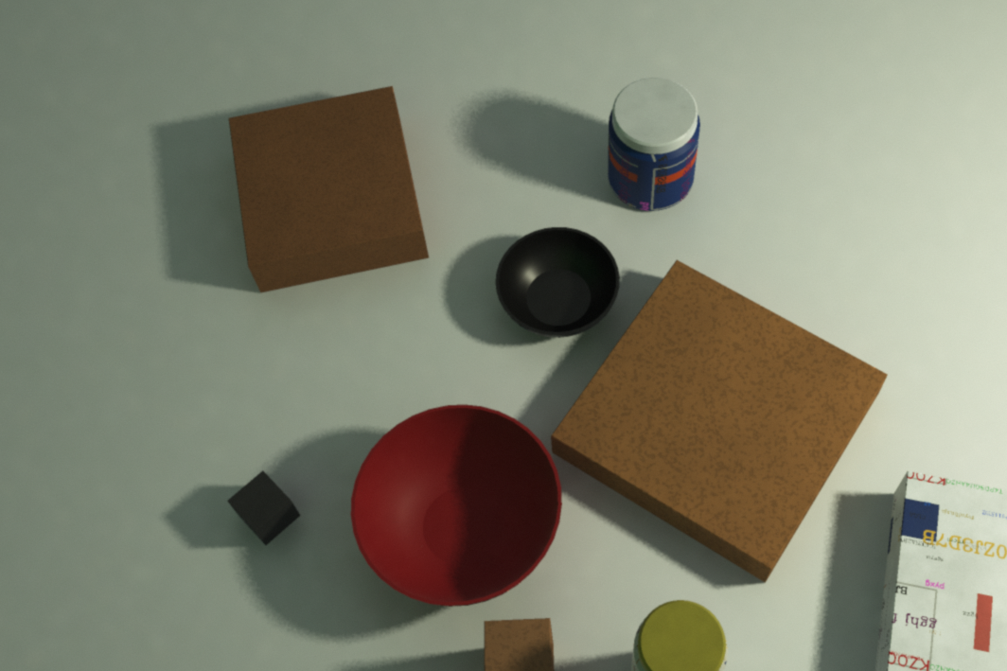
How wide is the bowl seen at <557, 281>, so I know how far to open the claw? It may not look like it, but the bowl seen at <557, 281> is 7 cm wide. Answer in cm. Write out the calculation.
Real size ~ 7.0 cm (given)
So the width is 7.0 cm.
